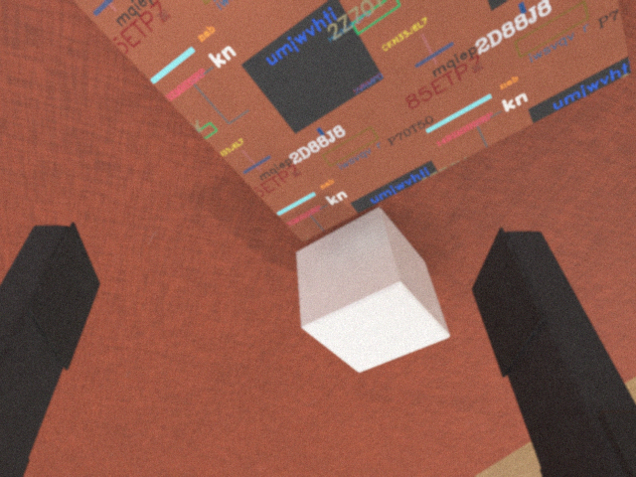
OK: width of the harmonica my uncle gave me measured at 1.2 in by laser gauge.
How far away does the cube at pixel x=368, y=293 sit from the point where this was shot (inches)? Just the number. 8.8
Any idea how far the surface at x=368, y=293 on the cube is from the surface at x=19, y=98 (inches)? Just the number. 7.1
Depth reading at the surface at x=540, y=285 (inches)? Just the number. 4.1
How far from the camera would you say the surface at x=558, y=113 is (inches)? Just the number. 8.9
